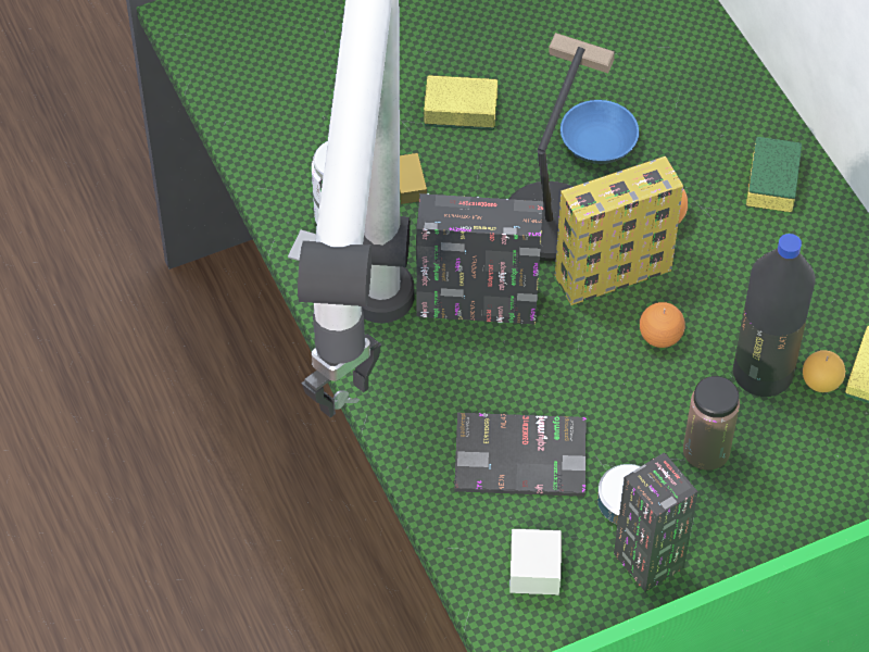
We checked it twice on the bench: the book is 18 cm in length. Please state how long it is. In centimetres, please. It's 18 cm long.
